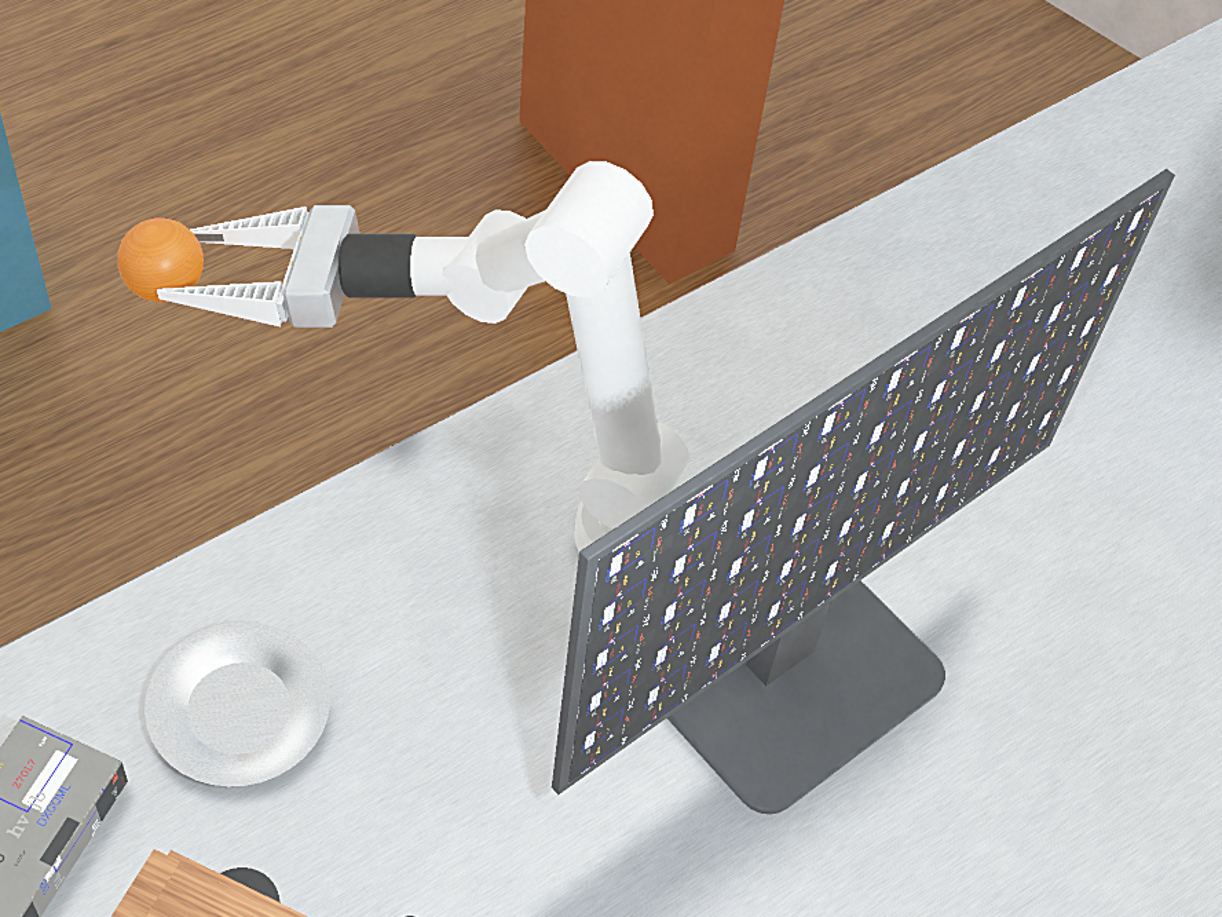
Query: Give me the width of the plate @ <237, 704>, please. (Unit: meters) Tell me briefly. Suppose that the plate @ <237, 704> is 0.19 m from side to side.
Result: The plate @ <237, 704> measures 0.19 m across.
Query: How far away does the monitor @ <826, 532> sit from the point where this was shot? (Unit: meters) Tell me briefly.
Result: In camera coordinates, the monitor @ <826, 532> has a depth of 1.73 m.
